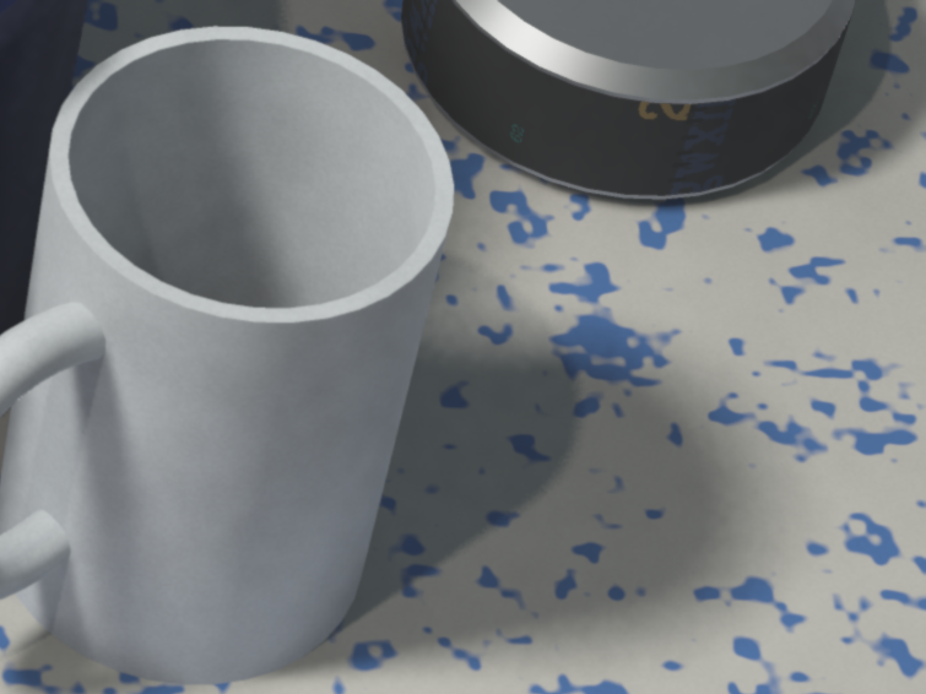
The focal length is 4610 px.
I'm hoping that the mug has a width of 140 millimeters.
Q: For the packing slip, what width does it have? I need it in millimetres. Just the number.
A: 66
